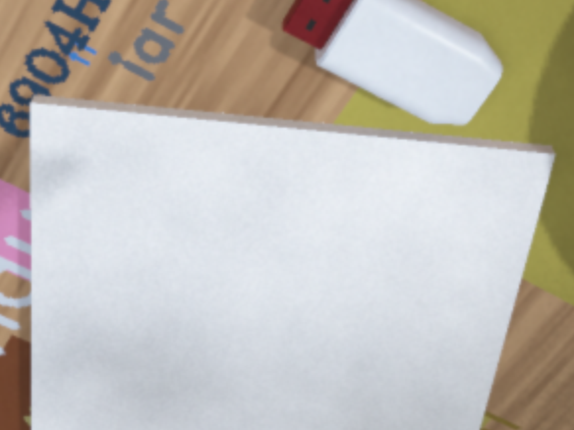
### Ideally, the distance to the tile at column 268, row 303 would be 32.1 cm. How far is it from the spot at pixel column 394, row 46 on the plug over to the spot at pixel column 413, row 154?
2.8 cm

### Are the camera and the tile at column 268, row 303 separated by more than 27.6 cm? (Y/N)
N

